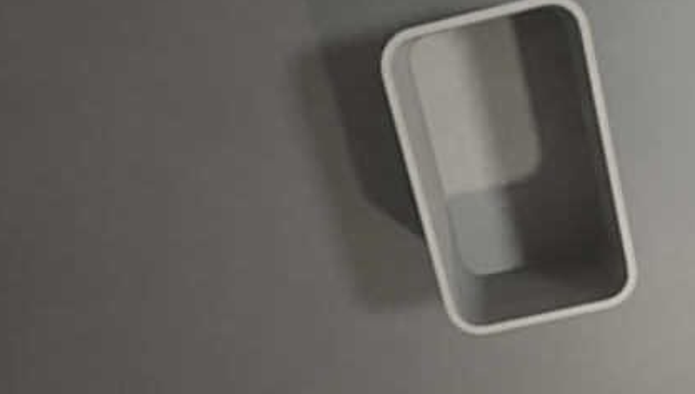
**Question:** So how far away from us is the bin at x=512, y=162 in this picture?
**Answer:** ~389 mm

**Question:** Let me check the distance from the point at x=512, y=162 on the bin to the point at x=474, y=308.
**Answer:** ~89 mm

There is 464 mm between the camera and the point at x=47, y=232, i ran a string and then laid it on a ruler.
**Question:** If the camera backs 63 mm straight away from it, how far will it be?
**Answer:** 527 mm

